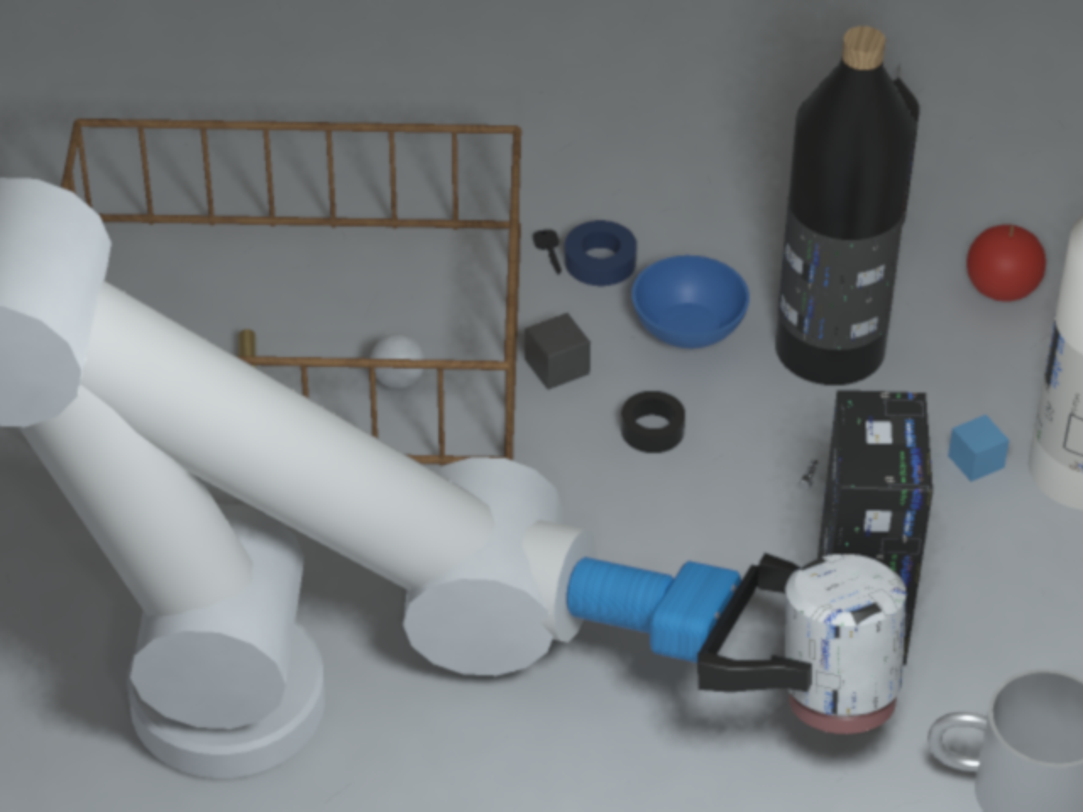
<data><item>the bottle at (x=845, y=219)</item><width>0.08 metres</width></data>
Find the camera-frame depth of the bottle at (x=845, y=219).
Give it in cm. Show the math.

Real span ≈ 8.0 cm, as given
Edge pixels: (788, 199), (902, 212)
Apparent span = √((902 - 788)² + (212 - 199)²) = 115 px
Focal length ≈ 2940 px
Depth = focal length × real span / apparent span = 2940 × 8.0 / 115 = 204.5 cm
